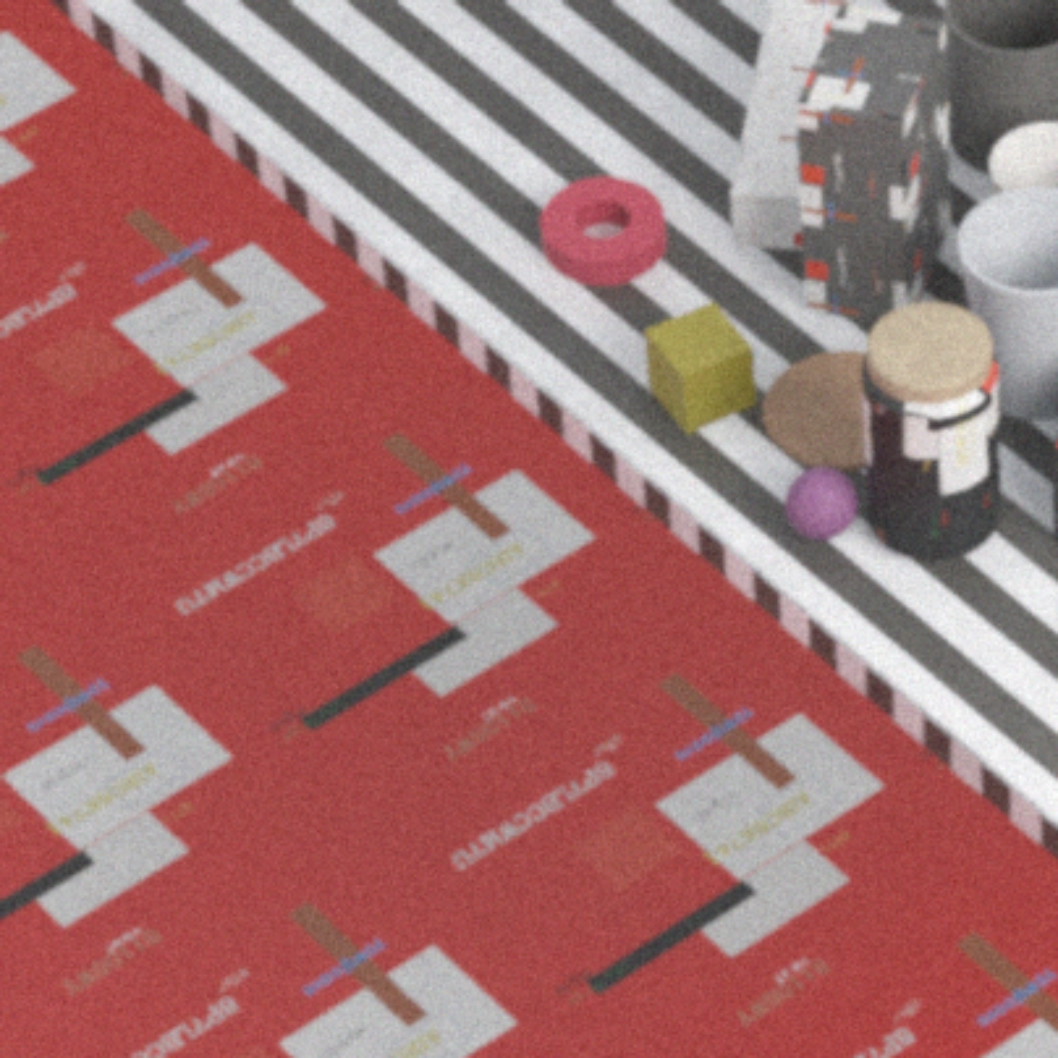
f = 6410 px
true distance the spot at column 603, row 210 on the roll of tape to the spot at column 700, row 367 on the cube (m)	0.18
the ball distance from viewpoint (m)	3.48
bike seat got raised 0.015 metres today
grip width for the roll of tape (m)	0.07
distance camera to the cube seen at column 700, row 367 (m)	3.54
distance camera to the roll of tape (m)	3.68
